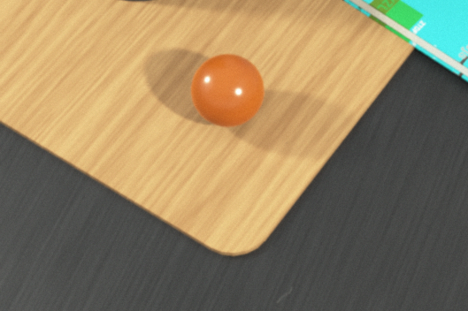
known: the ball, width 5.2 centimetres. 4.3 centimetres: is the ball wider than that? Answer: Yes
